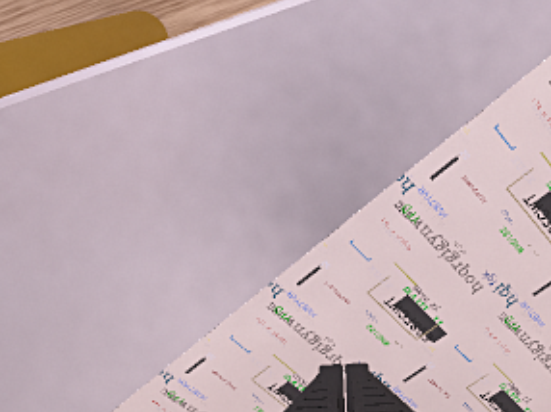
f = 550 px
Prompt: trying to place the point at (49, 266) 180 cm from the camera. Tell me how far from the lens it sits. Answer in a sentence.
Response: The depth at the point at (49, 266) is 19.8 cm.

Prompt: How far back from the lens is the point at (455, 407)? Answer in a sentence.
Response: Seen from the camera, the point at (455, 407) lies at a depth of 20.6 cm.

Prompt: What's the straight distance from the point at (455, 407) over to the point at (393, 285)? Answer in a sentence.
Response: The point at (455, 407) and the point at (393, 285) are 6.2 cm apart.

